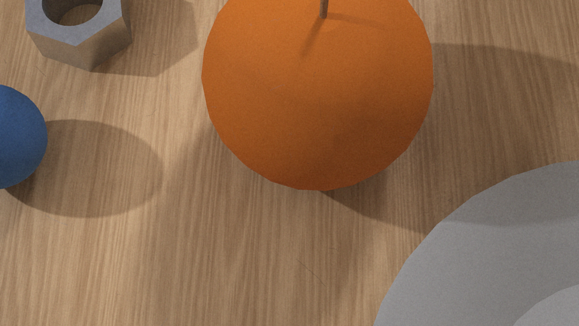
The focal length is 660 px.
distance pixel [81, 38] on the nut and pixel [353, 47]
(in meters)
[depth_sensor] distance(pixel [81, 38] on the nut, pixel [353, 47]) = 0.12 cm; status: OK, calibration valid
That 0.12 cm doesn't fit this picture. I'd estimate 0.121 metres.
